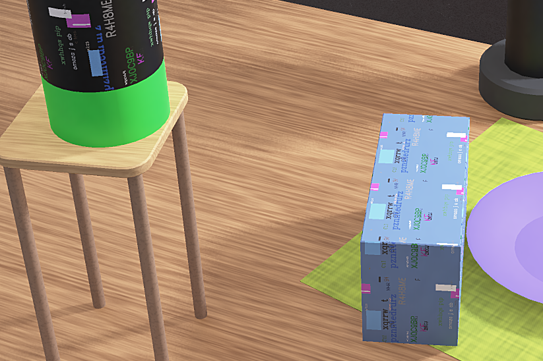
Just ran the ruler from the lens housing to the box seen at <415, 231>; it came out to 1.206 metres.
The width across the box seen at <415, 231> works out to 0.1 metres.
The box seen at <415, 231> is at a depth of 1.206 metres.
